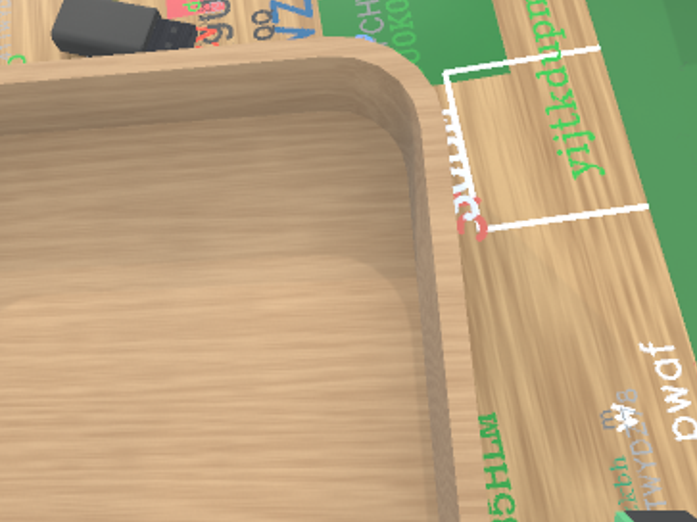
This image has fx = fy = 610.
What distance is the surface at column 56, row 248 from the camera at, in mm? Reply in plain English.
Estimated at 160 millimetres.

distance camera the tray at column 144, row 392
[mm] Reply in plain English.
Roughly 151 millimetres.

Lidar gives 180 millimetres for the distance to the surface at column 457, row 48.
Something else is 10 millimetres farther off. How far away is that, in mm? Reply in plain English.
Going by the figure you gave, it's 190 millimetres.

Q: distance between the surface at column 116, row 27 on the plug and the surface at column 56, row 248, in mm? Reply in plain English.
It comes to 66 millimetres.

